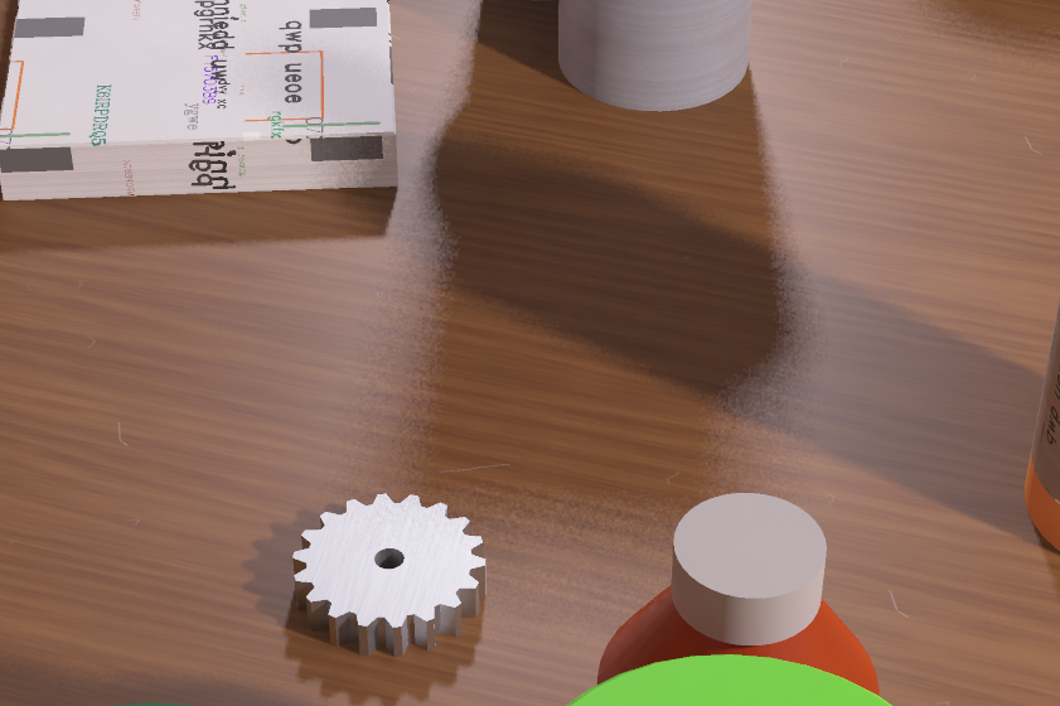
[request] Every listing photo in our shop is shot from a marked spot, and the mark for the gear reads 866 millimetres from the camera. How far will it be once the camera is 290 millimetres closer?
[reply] 576 millimetres
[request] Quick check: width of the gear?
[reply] 67 millimetres
